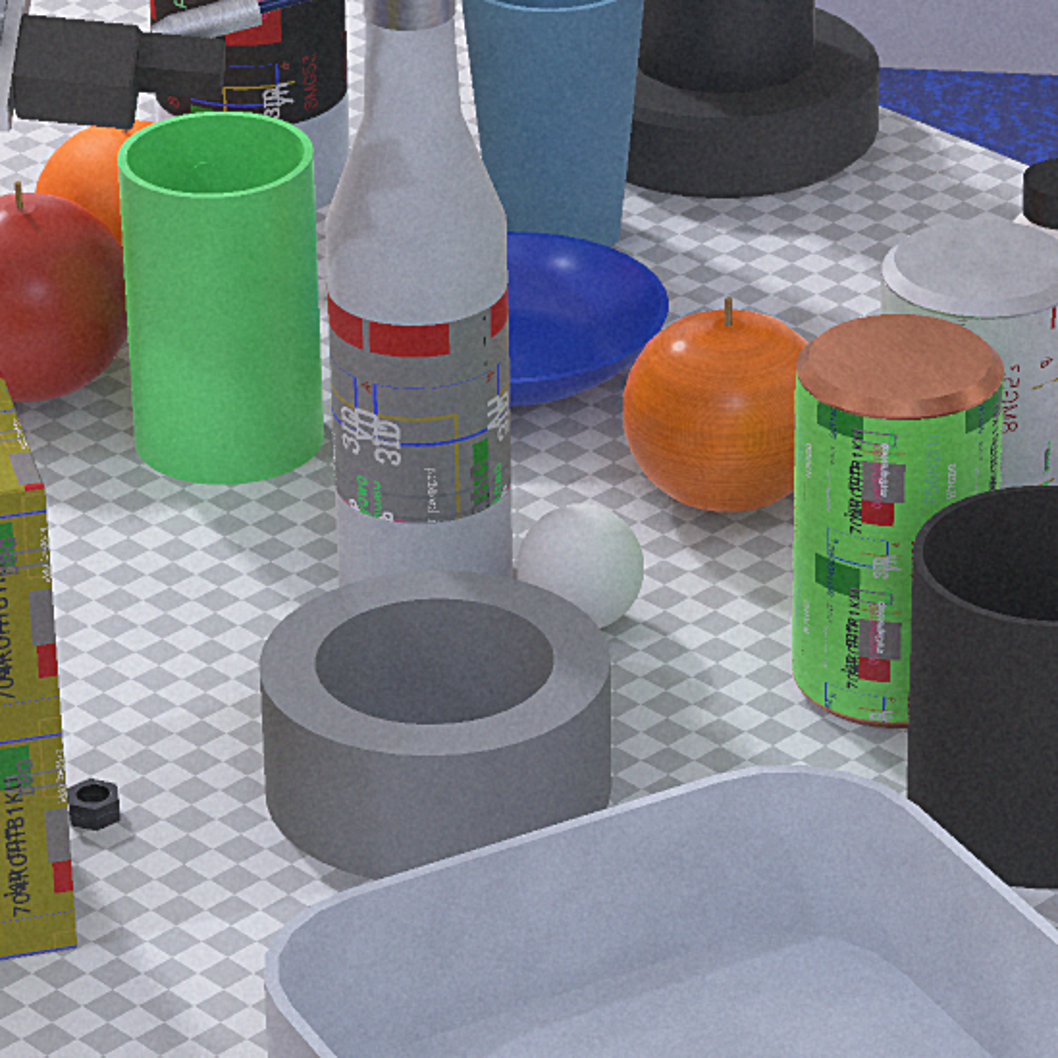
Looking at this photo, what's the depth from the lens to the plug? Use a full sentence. The plug has a depth from the camera of 1.63m.
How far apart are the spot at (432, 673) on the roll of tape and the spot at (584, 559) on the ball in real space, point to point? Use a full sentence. The distance from the spot at (432, 673) on the roll of tape to the spot at (584, 559) on the ball is 0.07m.
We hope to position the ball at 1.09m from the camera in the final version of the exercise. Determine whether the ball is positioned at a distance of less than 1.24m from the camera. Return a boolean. False
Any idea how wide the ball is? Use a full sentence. Measured across, the ball comes to 0.04m.
